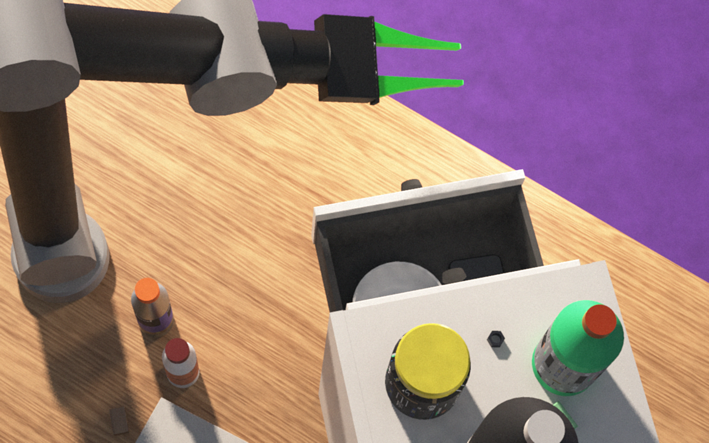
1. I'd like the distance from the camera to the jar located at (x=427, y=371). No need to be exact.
1.3 m.
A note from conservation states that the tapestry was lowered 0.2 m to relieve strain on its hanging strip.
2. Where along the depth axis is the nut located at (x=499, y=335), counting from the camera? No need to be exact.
1.4 m.
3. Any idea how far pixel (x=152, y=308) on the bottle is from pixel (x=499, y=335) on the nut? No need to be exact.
0.5 m.
